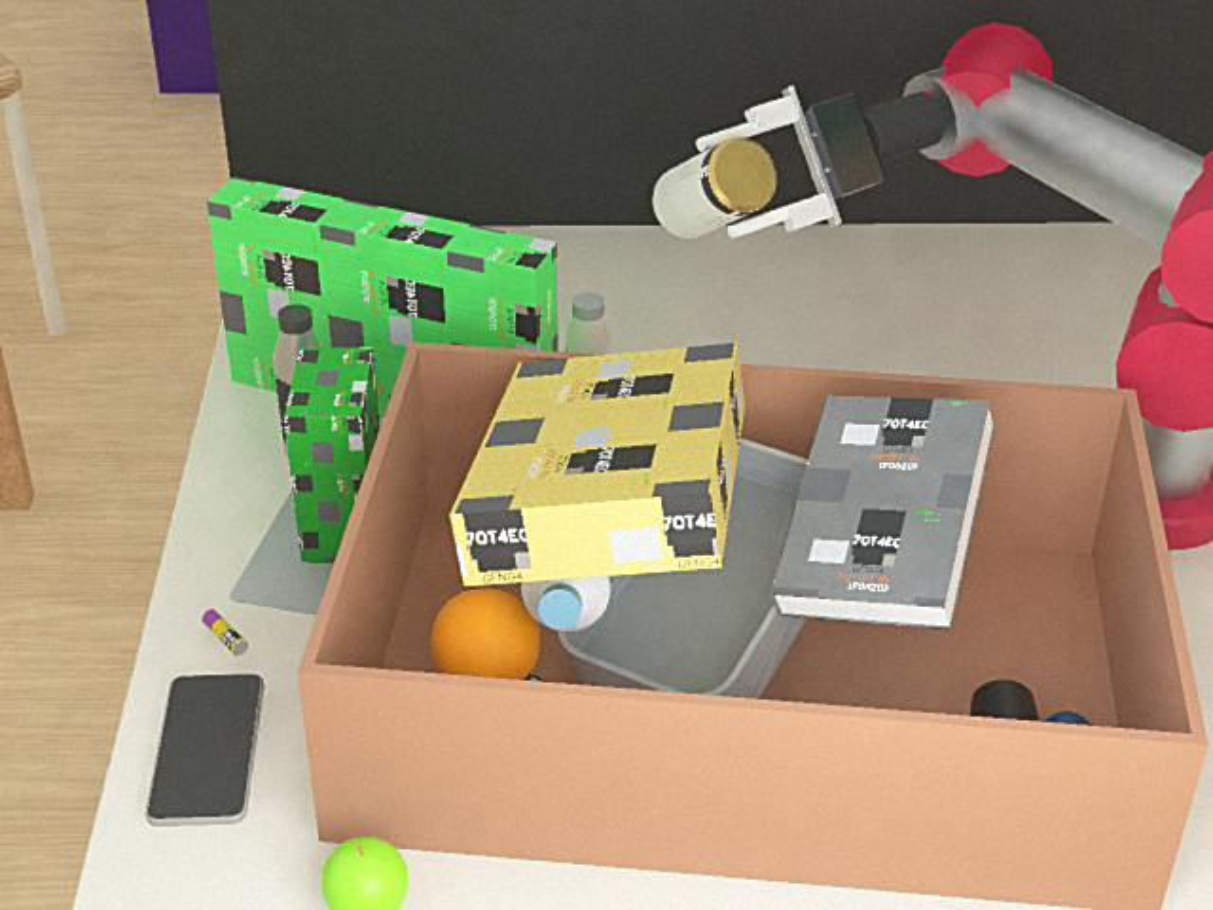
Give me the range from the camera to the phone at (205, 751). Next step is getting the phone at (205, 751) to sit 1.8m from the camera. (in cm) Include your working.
Physical span ≈ 7.2 cm
Opposite edges: (160, 744), (252, 756)
Span in the image = √((252 − 160)² + (756 − 744)²) = 93 px
Focal length ≈ 1870 px
Distance from the camera = focal length × physical span ÷ span in the image = 1870 × 7.2 ÷ 93 = 144.8 cm
